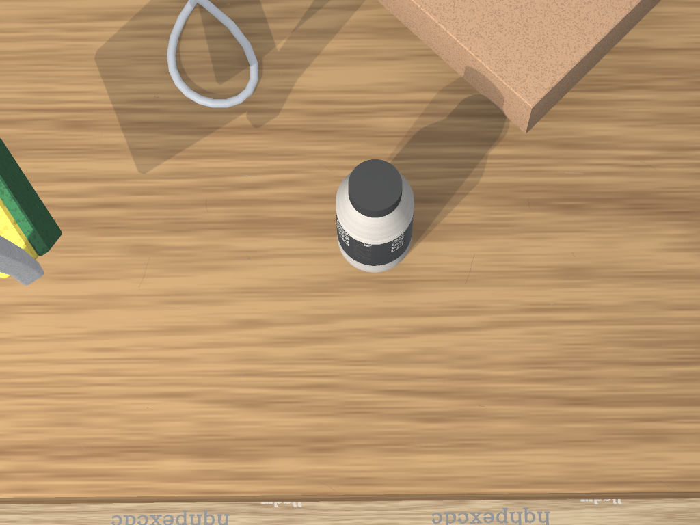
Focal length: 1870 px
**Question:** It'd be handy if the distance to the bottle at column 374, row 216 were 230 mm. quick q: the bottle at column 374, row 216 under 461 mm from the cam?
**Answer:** no

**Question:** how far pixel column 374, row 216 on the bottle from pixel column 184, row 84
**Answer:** roughly 182 mm

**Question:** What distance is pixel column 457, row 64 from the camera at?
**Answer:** roughly 1145 mm

